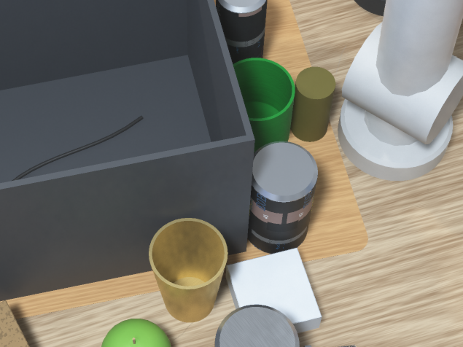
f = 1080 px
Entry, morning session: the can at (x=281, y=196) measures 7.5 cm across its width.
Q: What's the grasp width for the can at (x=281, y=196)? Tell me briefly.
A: 7.5 cm
